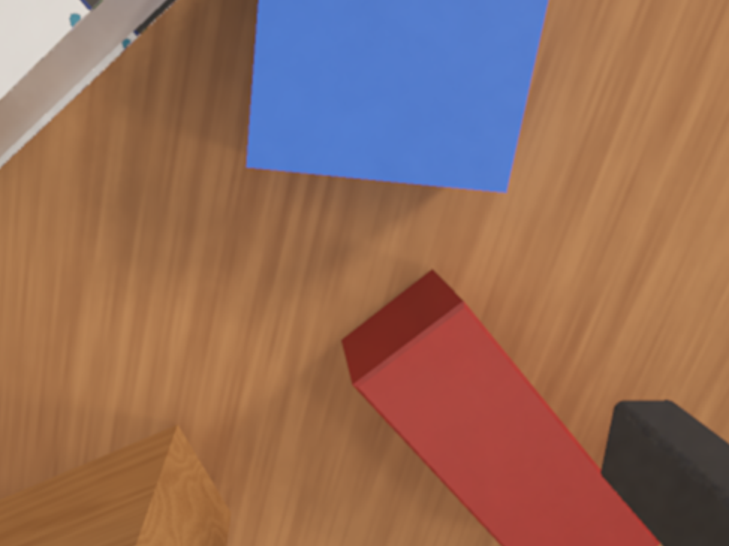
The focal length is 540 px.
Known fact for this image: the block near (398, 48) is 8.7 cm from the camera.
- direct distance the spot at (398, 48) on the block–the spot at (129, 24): 5.2 cm.
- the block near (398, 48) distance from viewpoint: 8.7 cm.
